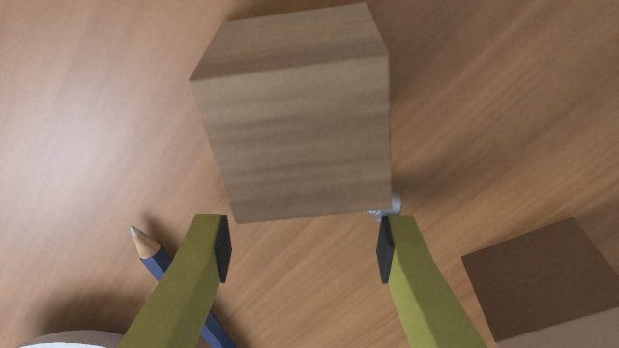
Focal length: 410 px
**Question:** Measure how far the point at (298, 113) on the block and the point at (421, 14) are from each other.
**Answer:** About 54 mm

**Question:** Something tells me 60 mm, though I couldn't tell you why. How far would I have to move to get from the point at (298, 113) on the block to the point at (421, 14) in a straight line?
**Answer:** About 54 mm

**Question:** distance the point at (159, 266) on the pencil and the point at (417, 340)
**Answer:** About 102 mm

